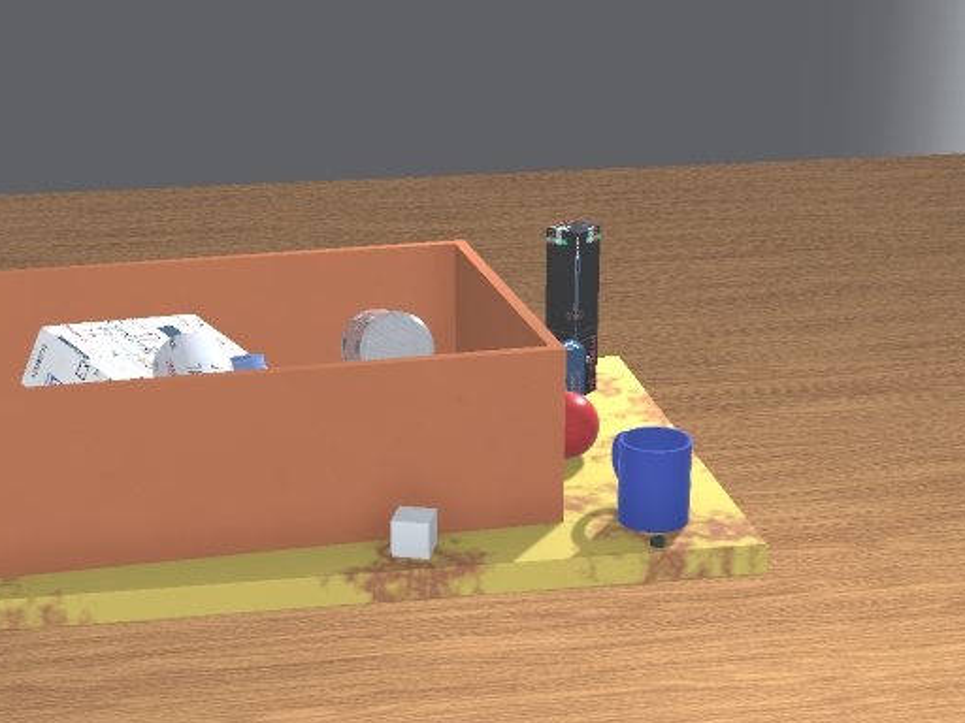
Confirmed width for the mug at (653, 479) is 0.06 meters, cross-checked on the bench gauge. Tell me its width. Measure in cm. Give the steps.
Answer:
Actual size = 6.0 cm (as stated)
There's nothing to calculate: the width is 6.0 cm.
